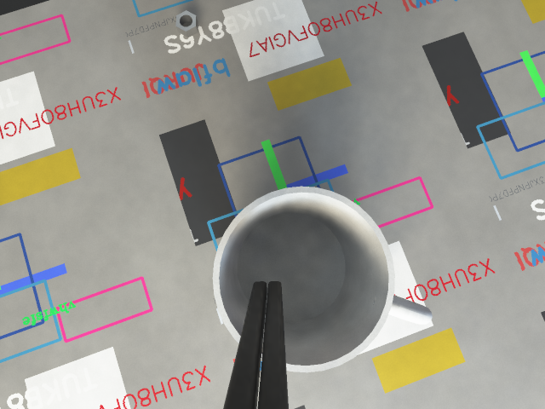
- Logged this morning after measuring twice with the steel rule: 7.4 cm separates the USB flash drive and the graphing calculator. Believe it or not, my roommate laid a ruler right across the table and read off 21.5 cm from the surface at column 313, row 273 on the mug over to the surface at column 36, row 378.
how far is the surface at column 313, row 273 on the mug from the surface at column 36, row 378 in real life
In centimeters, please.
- 21.5 cm.
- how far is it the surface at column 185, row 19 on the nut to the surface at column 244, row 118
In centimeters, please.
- Approximately 9.7 cm.
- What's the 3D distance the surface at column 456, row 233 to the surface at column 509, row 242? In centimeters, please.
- Approximately 4.1 cm.
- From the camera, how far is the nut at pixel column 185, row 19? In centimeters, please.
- Approximately 28 cm.
